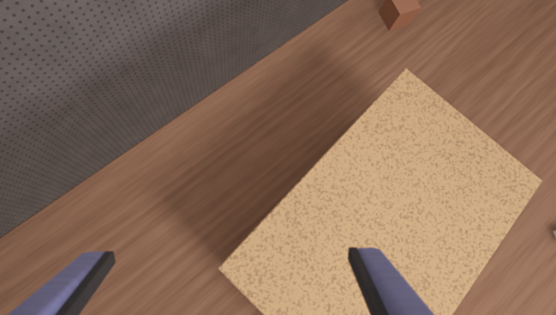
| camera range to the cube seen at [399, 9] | 37 cm. |
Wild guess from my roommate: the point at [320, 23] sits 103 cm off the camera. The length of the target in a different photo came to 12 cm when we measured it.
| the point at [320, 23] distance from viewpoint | 39 cm. |
